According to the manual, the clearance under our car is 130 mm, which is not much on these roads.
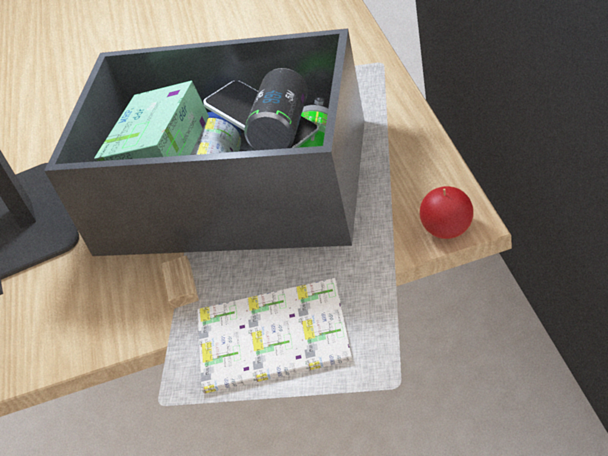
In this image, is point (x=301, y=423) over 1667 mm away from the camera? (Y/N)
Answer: Y.
